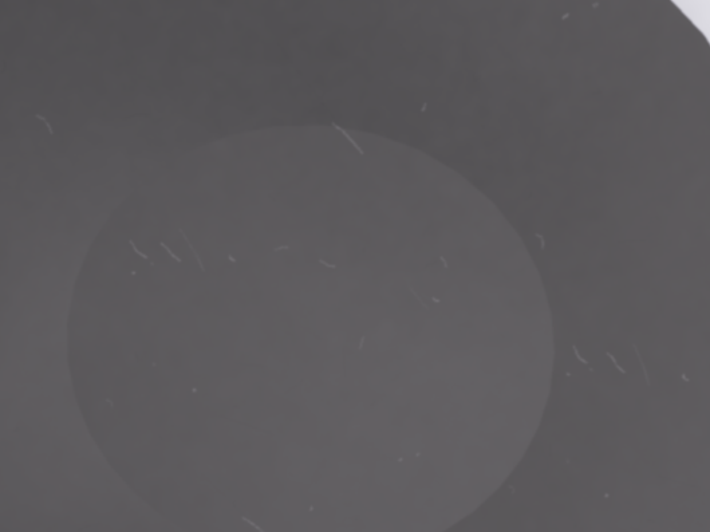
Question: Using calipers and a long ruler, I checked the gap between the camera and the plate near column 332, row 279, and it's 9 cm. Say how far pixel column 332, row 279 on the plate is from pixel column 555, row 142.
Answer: Approx. 4 cm.

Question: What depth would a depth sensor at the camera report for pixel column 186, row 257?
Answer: Approx. 8.9 cm.

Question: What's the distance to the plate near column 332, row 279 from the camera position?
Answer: 9 cm.

